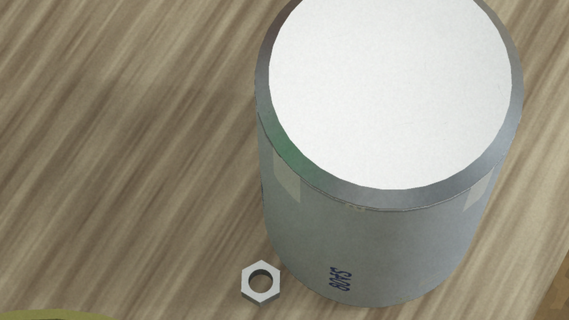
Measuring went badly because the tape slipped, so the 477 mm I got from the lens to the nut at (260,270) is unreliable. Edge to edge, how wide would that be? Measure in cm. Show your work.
Distance from the camera ≈ 43.8 cm
Endpoints: (241, 283), (279, 283)
Size in the image = 279 - 241 = 38 px
Focal length ≈ 1310 px
Actual size = distance from the camera × size in the image / focal length = 43.8 × 38 / 1310 = 1.3 cm
